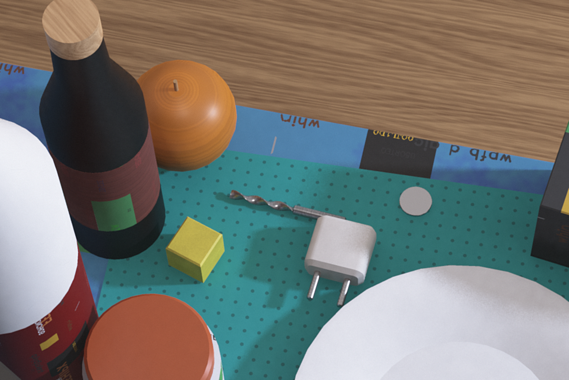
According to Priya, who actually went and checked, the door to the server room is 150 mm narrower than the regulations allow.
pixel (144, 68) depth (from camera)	2342 mm.
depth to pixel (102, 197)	1134 mm.
